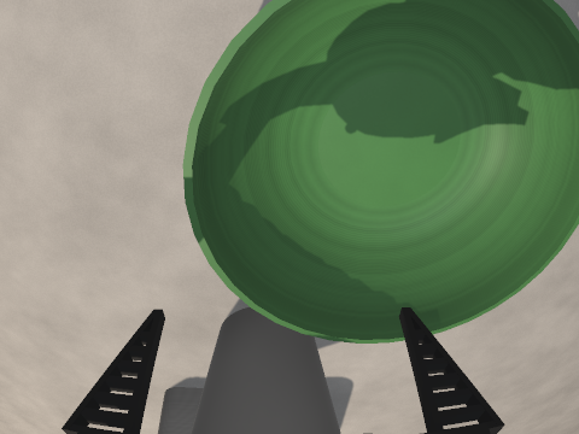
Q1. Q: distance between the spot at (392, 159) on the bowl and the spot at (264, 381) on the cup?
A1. 4.8 inches

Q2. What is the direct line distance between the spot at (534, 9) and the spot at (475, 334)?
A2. 9.1 inches

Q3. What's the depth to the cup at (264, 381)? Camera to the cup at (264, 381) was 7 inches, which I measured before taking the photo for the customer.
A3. 7 inches

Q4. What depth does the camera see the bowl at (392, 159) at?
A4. 6.8 inches

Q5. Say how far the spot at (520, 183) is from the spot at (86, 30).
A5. 7.9 inches

